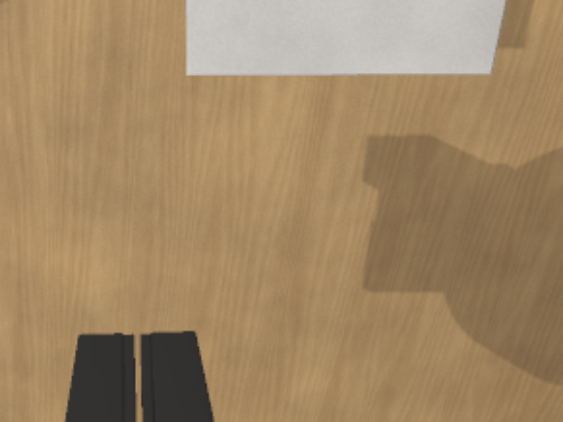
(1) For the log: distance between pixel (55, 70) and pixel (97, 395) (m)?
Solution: About 0.19 metres apart.
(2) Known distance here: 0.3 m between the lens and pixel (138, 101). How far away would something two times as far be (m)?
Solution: Going by the figure you gave, it's 0.6 metres.
